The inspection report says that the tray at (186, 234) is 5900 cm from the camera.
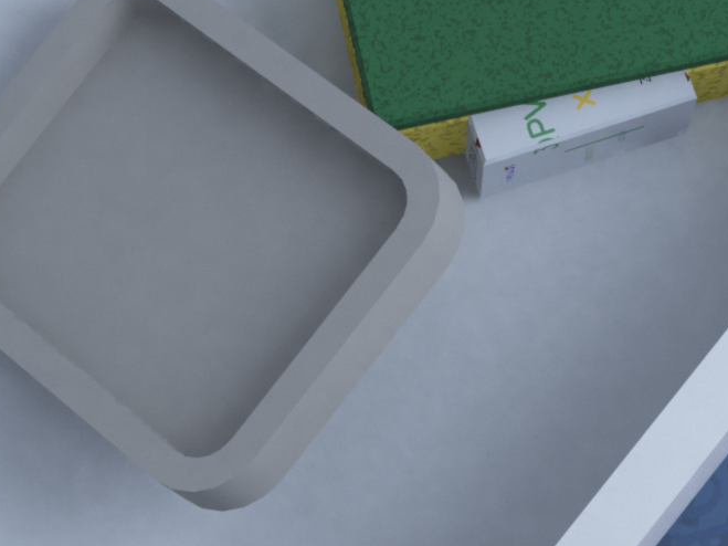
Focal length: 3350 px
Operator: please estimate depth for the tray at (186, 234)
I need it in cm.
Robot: It looks closer to 66.1 cm, so I'd double-check that 5900 cm.
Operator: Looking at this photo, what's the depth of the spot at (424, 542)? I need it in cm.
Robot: 67.4 cm.
